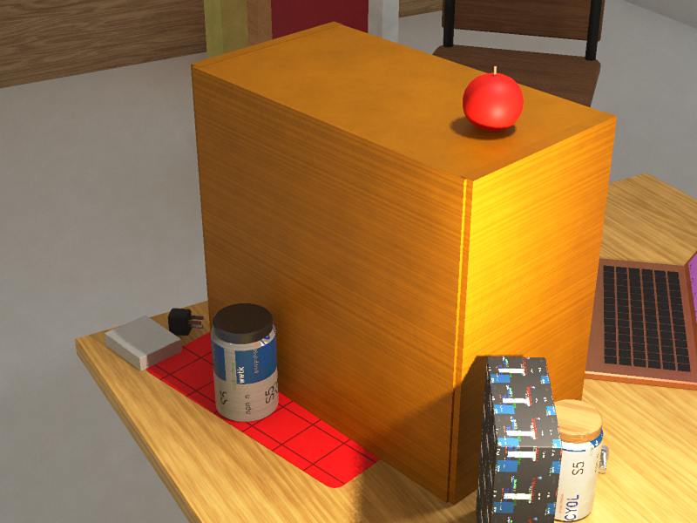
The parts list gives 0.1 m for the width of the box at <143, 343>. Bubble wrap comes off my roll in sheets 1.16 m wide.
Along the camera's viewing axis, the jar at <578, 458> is 1.63 m out.
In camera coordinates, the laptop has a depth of 2.13 m.
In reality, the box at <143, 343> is 0.1 m wide.
